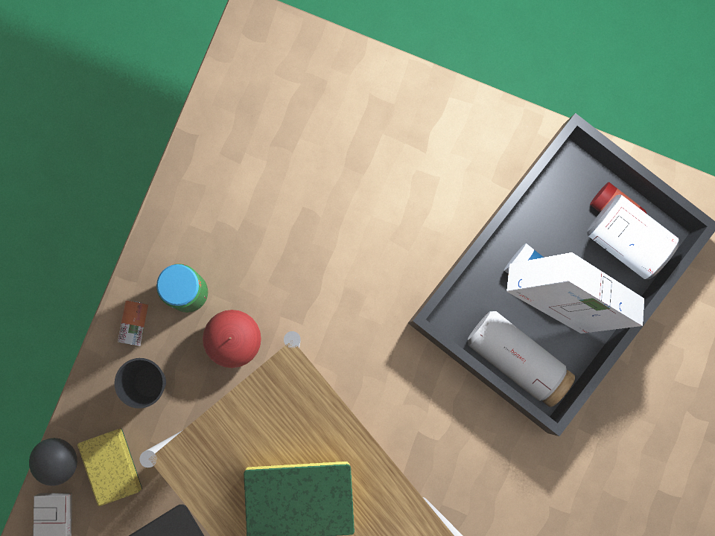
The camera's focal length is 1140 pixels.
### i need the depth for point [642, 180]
about 1.65 meters

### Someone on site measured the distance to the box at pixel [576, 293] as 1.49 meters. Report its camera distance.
1.49 meters

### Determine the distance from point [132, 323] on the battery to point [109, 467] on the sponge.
about 0.2 meters

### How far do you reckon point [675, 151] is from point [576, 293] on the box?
about 1.25 meters

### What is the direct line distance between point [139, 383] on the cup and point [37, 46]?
about 1.21 meters

